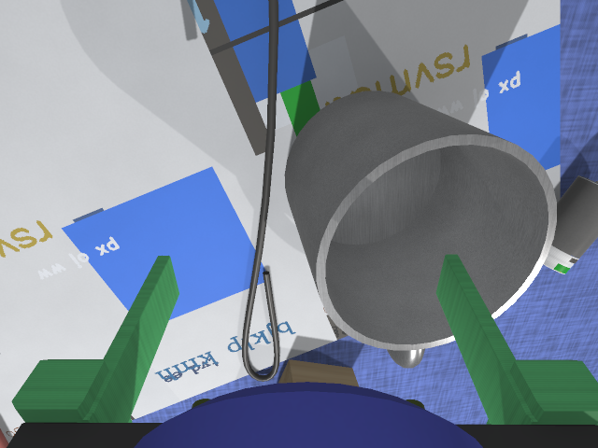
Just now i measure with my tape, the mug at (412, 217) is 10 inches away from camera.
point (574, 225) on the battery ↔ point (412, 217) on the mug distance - 4 inches
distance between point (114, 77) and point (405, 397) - 14 inches
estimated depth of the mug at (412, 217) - 10 inches
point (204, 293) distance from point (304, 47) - 7 inches
